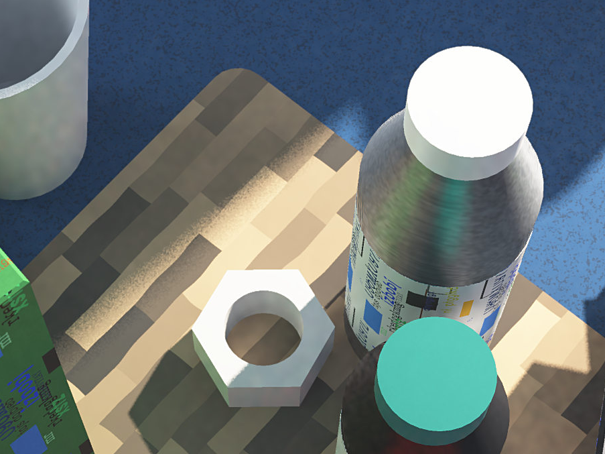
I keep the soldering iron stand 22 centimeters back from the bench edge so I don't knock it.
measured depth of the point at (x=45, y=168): 51 centimeters.
